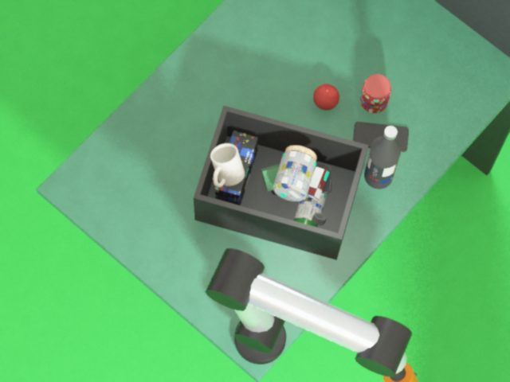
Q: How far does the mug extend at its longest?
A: 10 centimeters
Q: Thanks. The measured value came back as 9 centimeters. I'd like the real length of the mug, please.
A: 9 centimeters
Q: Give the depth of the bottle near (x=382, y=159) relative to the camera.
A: 318 centimeters
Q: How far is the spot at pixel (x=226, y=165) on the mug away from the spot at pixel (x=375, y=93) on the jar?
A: 41 centimeters
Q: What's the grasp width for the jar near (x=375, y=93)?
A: 6 centimeters
